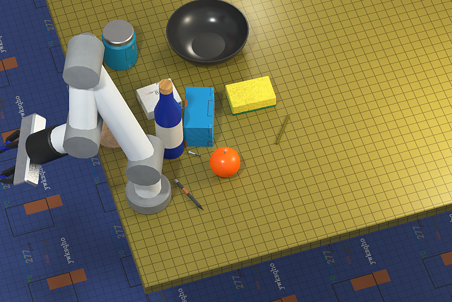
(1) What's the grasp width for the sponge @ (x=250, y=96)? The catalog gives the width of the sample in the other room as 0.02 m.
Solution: Looks like 0.07 m.
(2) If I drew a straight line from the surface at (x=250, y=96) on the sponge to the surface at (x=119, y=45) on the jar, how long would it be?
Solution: Estimated: 0.32 m.
